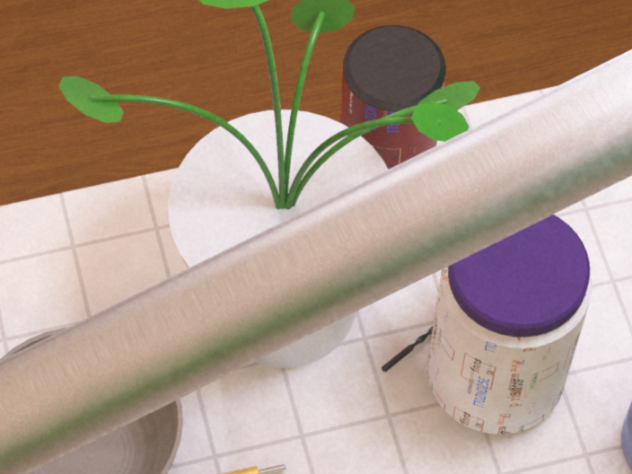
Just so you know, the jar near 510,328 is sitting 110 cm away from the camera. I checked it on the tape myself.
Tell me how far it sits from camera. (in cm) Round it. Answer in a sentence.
The answer is 110 cm.

